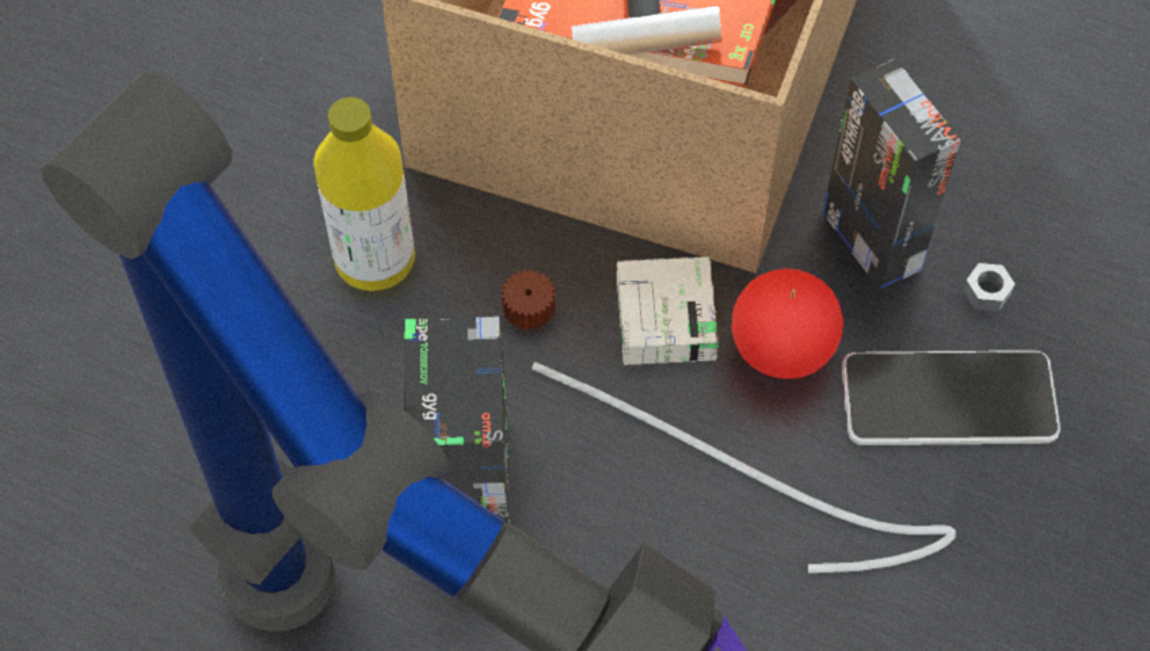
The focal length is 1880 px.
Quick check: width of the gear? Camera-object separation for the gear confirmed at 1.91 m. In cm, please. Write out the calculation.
Depth ≈ 191.0 cm (given)
Endpoints: (502, 300), (553, 300)
Span in the image = 553 - 502 = 51 px
True span = depth · span in the image / focal length = 191.0 · 51 / 1880 = 5.2 cm
